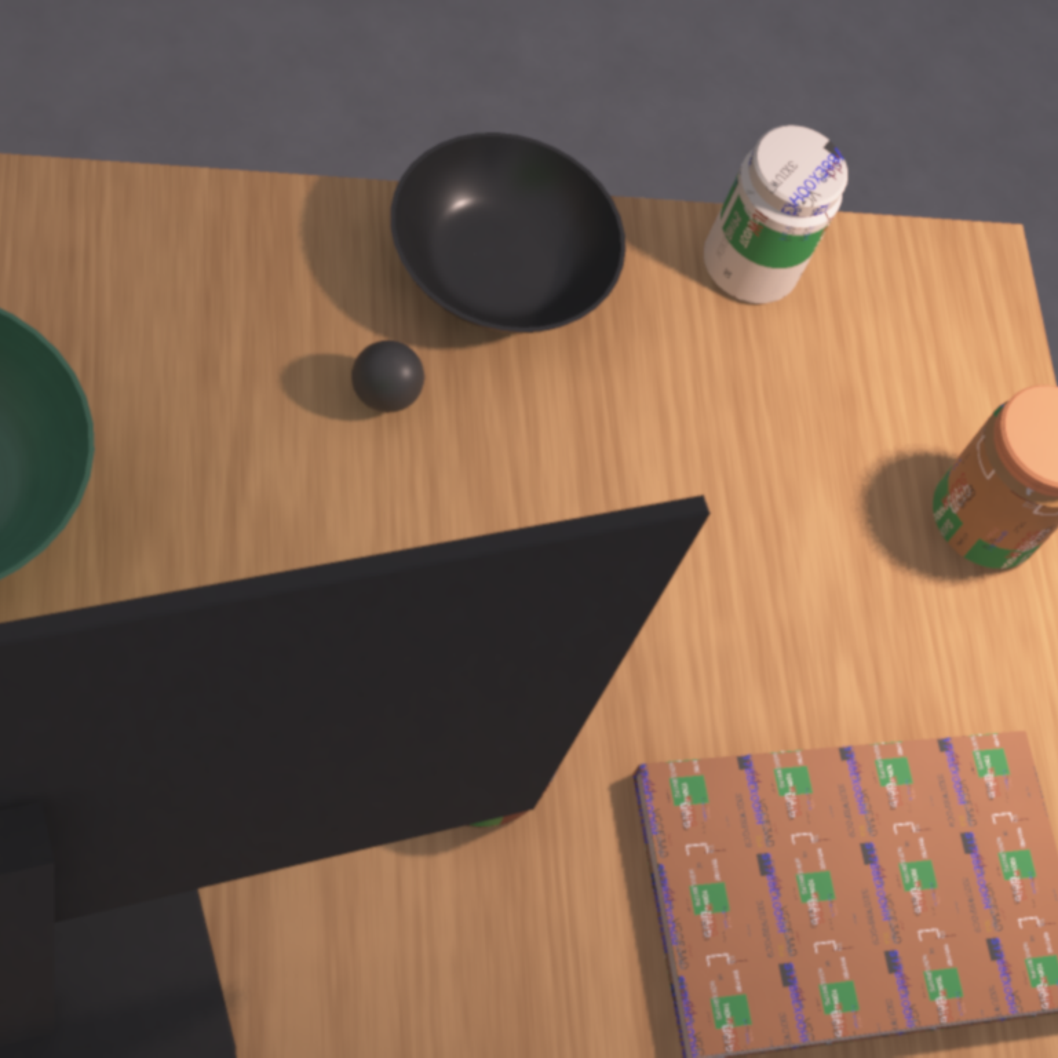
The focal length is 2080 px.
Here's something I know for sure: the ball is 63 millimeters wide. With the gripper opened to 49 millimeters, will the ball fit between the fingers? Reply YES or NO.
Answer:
NO
